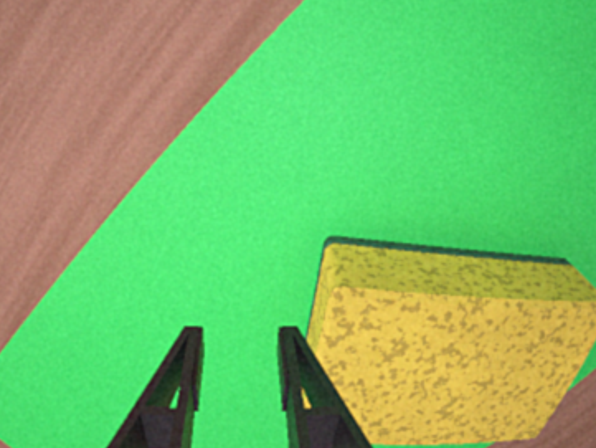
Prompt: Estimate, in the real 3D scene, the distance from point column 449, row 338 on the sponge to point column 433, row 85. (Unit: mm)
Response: About 85 mm.

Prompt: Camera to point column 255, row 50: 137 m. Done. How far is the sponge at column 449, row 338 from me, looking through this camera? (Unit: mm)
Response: About 136 mm.

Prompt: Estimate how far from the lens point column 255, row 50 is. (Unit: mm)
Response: 137 m can't be right. It looks like about 137 mm.

